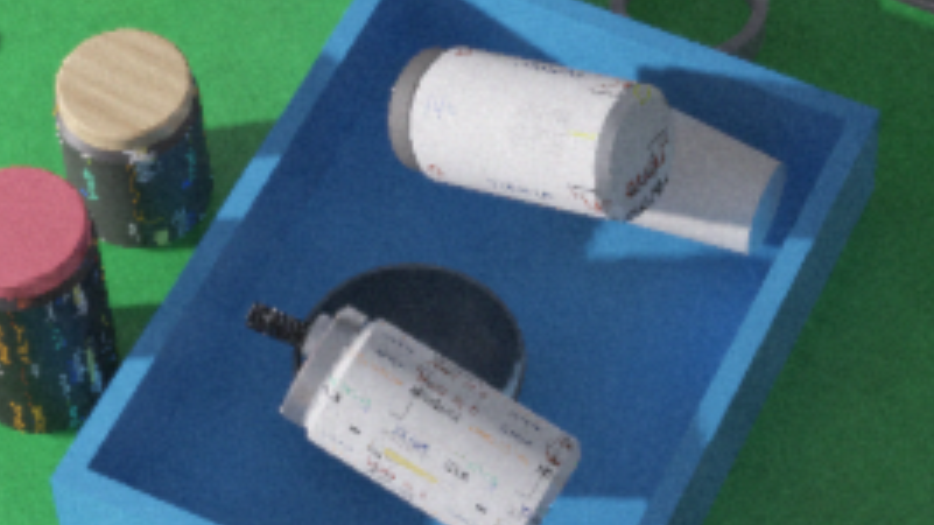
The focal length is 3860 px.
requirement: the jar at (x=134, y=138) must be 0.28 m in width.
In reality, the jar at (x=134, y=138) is 0.08 m wide.
